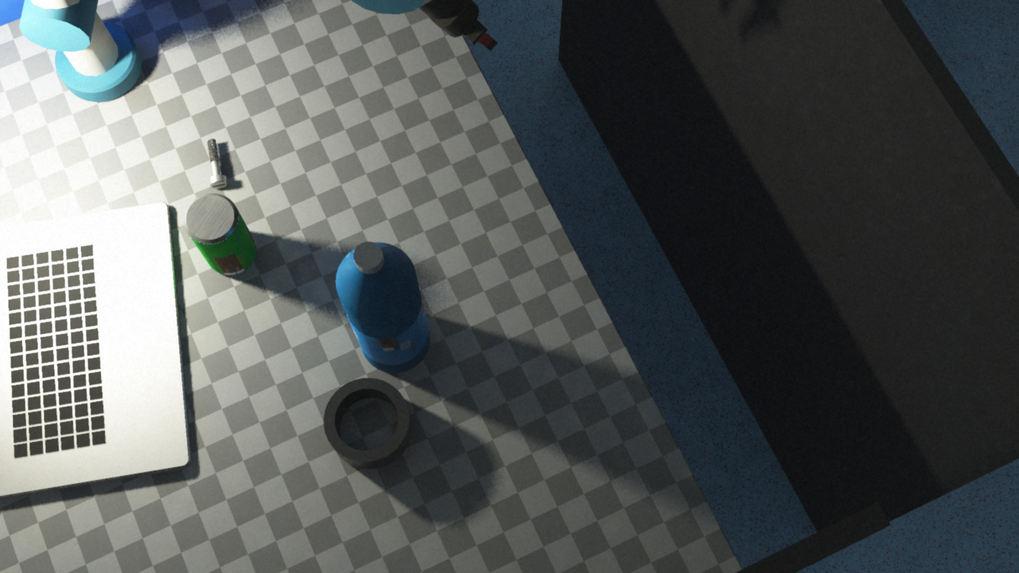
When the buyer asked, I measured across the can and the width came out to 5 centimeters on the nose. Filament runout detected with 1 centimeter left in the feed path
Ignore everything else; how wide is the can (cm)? 5 centimeters
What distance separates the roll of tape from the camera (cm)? roughly 119 centimeters
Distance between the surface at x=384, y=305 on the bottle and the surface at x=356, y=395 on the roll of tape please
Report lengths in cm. roughly 18 centimeters
